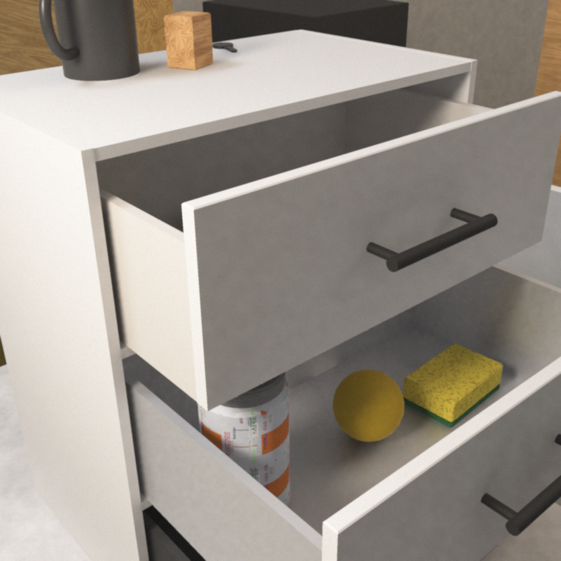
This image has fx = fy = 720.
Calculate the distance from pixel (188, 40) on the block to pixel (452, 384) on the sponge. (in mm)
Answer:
Roughly 415 millimetres in a straight line.
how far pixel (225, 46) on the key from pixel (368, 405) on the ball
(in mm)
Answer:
Looks like 410 millimetres.
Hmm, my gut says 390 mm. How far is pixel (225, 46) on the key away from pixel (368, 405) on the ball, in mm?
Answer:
Roughly 410 millimetres in a straight line.
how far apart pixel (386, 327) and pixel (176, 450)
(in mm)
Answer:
Around 362 millimetres.
